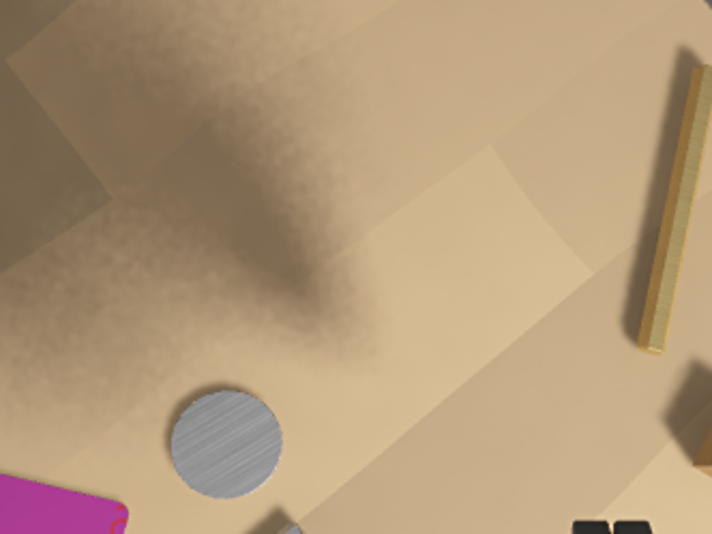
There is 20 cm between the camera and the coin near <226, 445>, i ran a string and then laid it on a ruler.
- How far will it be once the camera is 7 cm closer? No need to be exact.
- Going by the figure you gave, it's 13 cm.
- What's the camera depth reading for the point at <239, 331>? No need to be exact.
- The camera is 21 cm from the point at <239, 331>.
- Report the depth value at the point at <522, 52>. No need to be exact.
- The depth is 22 cm.
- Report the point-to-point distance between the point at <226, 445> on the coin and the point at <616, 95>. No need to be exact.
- Straight line: 13 cm.
